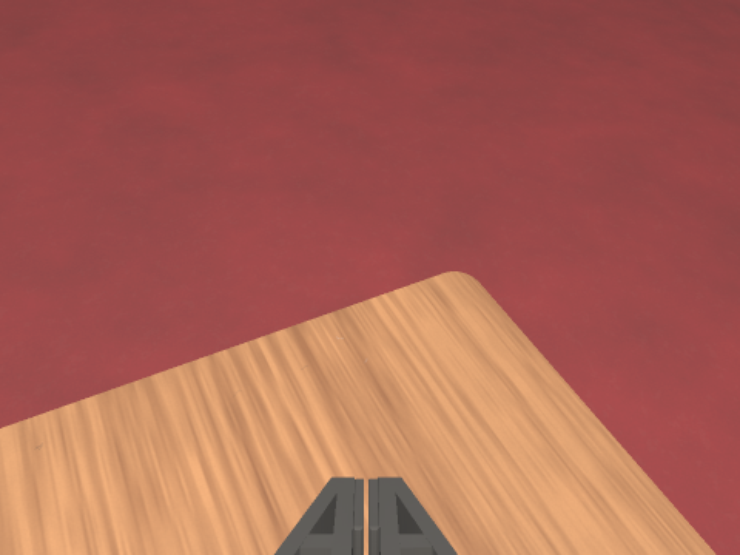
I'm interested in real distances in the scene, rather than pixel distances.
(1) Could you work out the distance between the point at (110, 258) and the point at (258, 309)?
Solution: 0.069 m
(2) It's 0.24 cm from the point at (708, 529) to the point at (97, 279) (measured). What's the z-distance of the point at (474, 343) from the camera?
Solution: 0.225 m
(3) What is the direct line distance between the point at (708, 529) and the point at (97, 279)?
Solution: That 0.24 cm doesn't fit this picture. I'd estimate 0.237 m.
